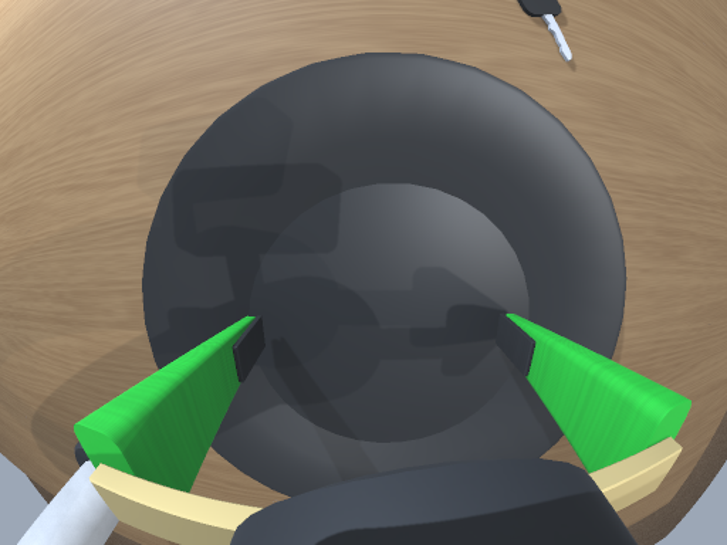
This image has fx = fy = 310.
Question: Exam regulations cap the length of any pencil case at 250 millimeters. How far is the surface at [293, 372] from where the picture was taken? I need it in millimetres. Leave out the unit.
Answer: 147

